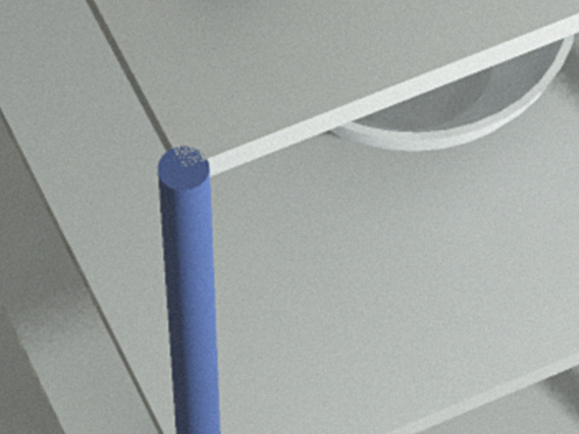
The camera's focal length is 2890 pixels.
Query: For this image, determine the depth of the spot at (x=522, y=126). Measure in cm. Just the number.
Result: 99.3
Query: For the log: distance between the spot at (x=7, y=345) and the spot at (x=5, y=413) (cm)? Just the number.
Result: 3.7
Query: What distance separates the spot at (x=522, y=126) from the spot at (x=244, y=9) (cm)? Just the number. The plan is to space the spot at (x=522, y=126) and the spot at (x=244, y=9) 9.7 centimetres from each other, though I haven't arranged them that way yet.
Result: 24
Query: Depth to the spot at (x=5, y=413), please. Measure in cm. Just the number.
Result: 138.7
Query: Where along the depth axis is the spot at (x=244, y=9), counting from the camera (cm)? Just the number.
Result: 77.2
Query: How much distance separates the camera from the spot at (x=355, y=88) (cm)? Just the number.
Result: 75.9
